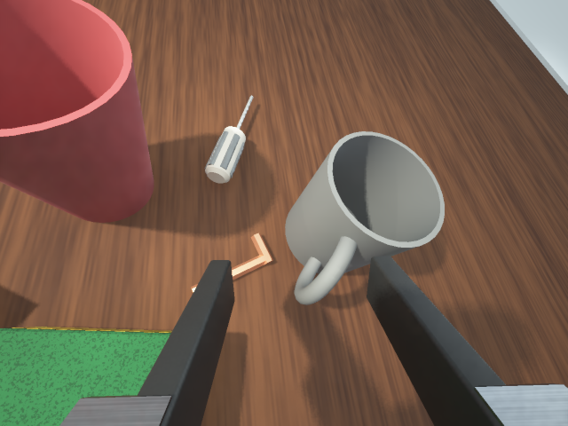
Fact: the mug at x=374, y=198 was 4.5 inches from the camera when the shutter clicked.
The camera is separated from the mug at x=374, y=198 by 4.5 inches.
